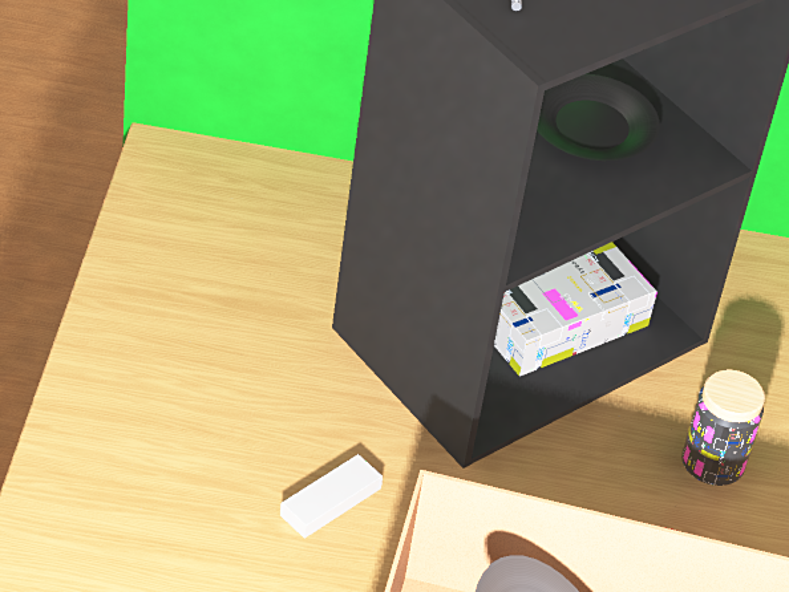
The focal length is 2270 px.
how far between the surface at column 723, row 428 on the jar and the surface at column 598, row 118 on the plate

0.37 m

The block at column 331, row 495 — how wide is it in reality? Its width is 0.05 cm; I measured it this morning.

About 0.05 m, going by the photo. Is 0.05 cm a typo?

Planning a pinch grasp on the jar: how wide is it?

0.07 m

